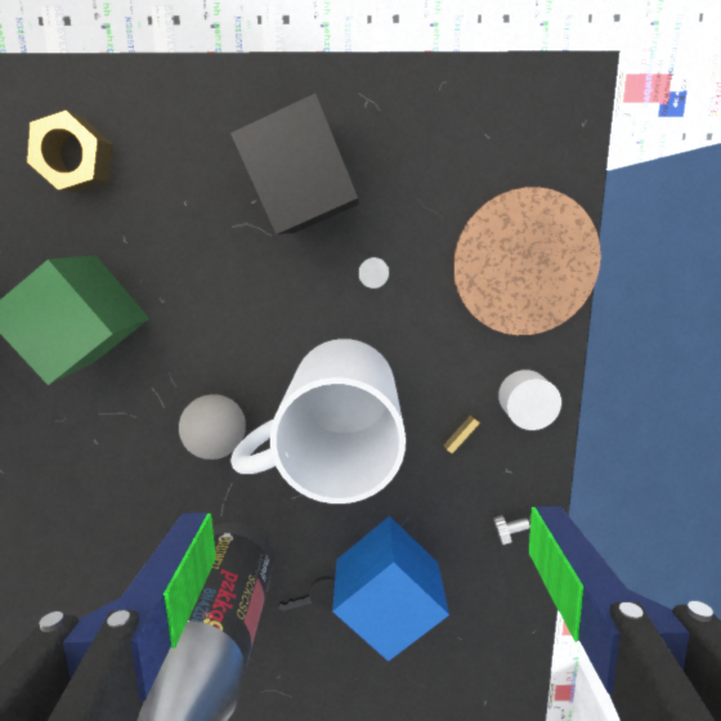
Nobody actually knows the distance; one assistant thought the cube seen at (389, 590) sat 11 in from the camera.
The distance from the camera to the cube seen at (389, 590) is 13 in.
